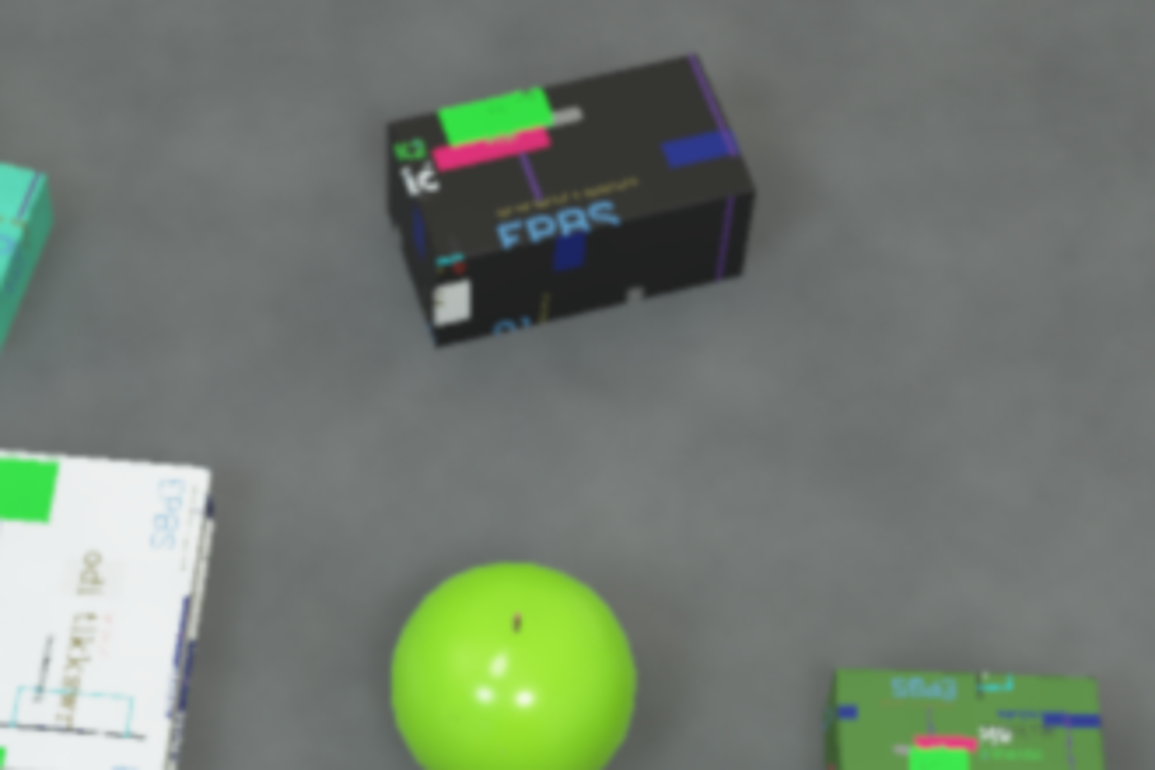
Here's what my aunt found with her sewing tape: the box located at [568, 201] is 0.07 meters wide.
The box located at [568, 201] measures 0.07 meters across.
